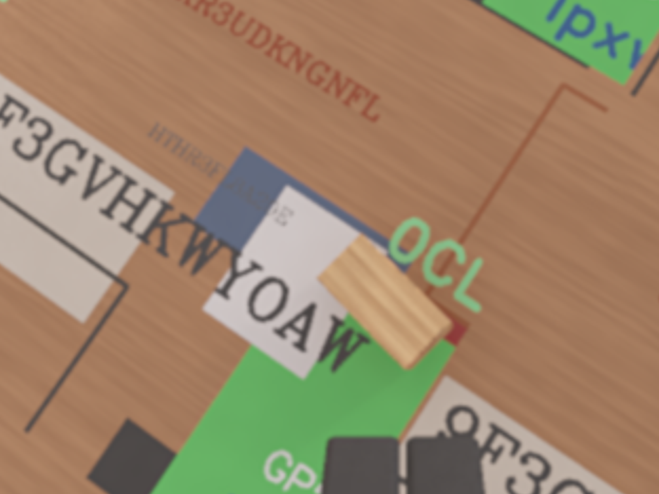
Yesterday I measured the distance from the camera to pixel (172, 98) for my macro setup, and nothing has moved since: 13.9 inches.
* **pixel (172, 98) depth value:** 13.9 inches.
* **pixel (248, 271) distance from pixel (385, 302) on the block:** 2.4 inches.
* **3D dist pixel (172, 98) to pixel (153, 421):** 4.5 inches.
